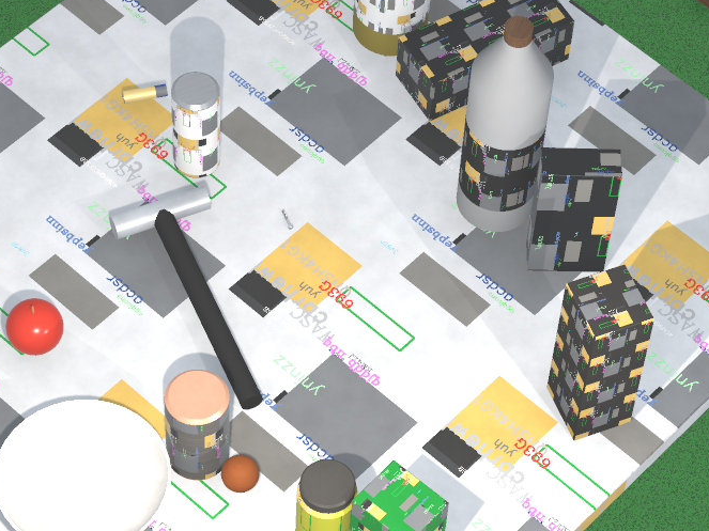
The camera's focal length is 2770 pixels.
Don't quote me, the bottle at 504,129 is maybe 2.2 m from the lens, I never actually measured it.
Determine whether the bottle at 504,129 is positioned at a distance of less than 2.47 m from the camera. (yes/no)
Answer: no
